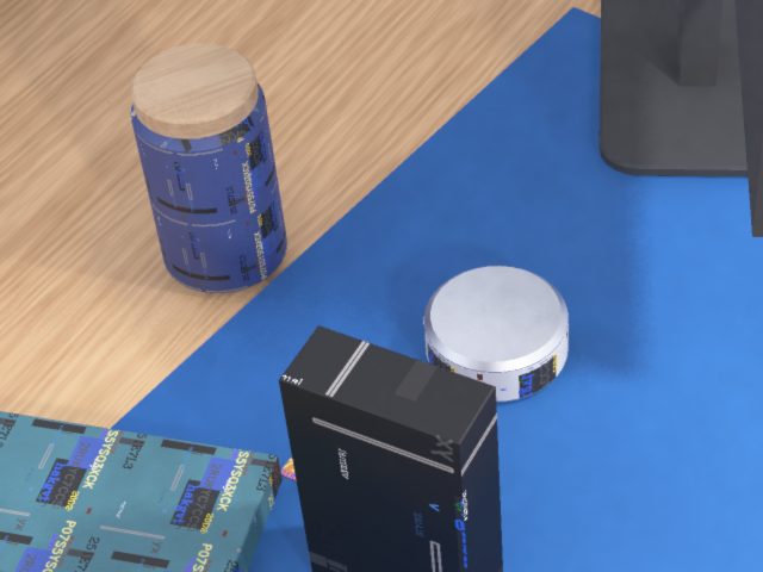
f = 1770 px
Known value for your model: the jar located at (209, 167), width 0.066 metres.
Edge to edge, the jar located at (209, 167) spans 0.066 metres.
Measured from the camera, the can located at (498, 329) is 0.884 metres away.
